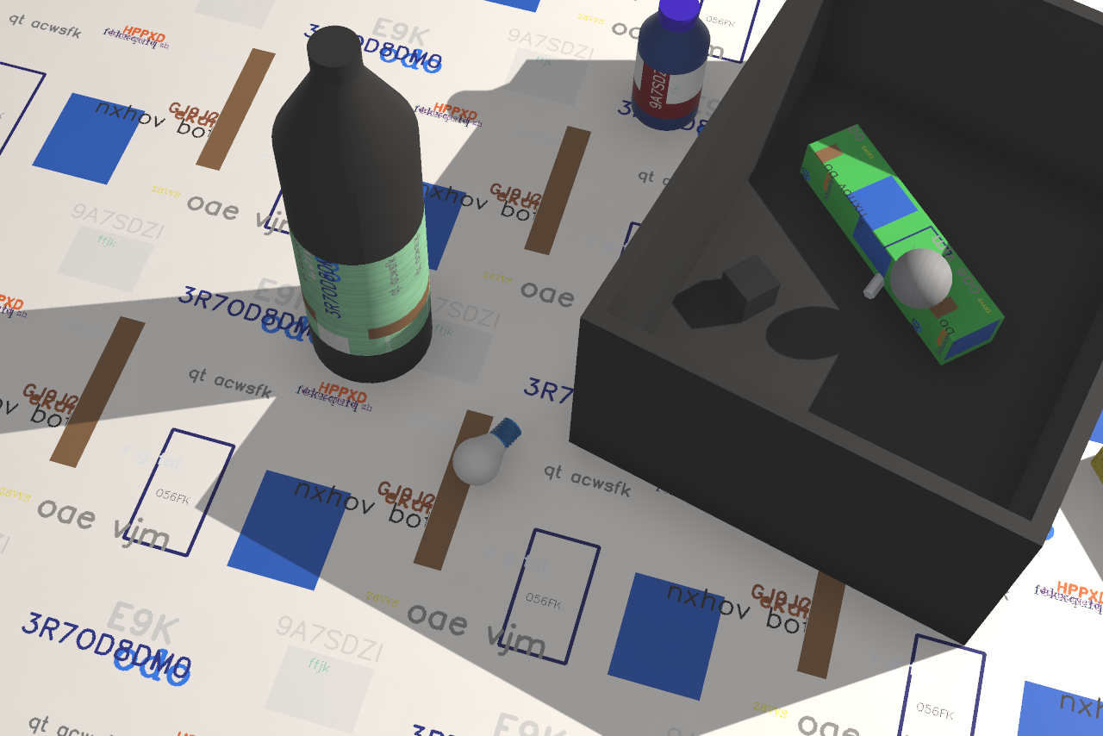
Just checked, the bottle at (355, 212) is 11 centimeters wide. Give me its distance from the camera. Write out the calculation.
Physical size = 11.0 cm (your figure)
Edge pixels: (287, 217), (422, 190)
Size in pixels = √((422 − 287)² + (217 − 190)²) = 138 px
Focal length ≈ 1570 px
Distance from the camera = focal length × physical size / size in pixels = 1570 × 11.0 / 138 = 125.1 cm
